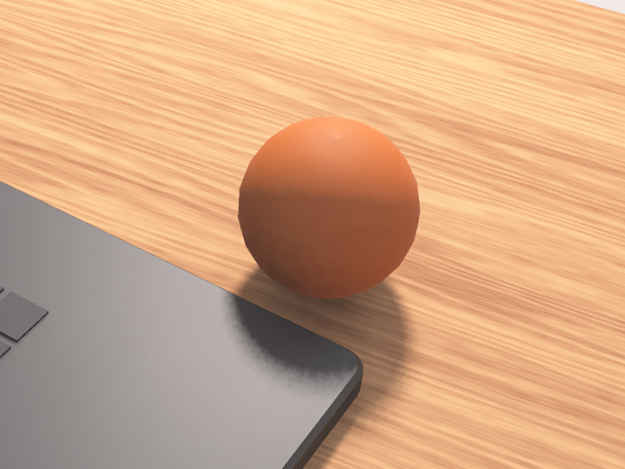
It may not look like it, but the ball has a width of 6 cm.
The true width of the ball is 6 cm.
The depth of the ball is 39.7 cm.
